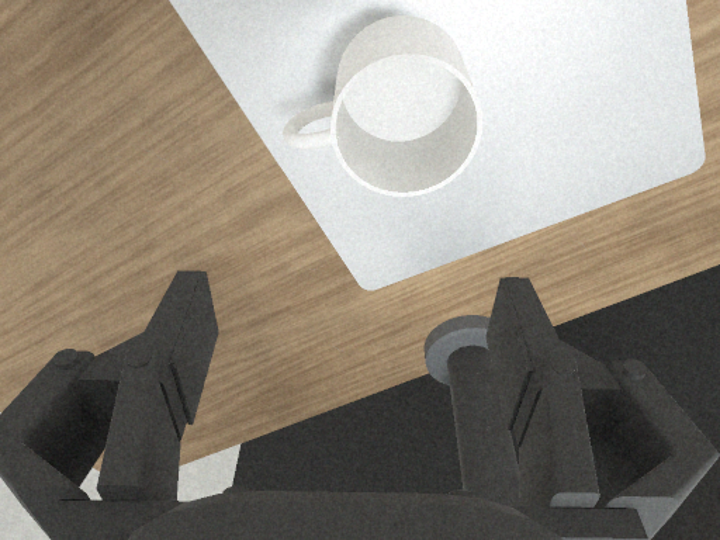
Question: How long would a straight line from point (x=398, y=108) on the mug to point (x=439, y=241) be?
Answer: It comes to 0.129 meters.

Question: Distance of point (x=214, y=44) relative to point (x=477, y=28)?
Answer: The distance is about 0.18 meters.

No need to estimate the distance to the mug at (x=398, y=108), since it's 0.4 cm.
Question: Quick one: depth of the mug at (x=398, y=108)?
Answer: About 0.4 meters, going by the photo. Is 0.4 cm a typo?

